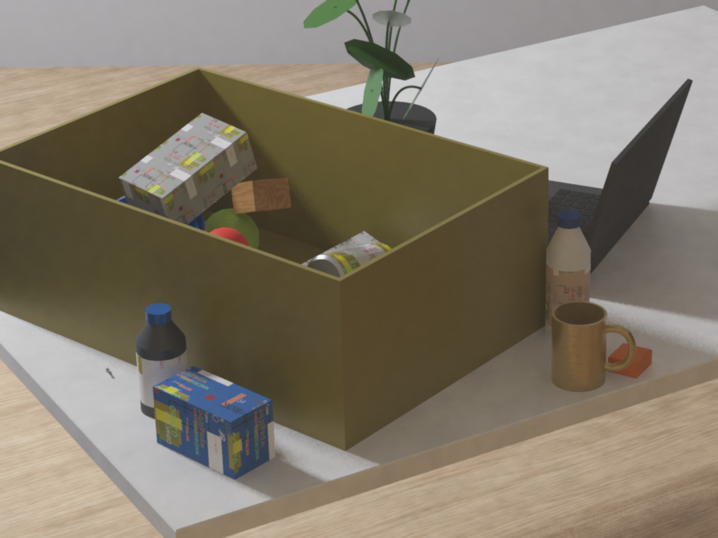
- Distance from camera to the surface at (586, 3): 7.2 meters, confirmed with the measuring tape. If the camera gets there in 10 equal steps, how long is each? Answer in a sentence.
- It works out to 0.72 meters.
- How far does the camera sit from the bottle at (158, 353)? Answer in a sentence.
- It's 3.36 meters away.
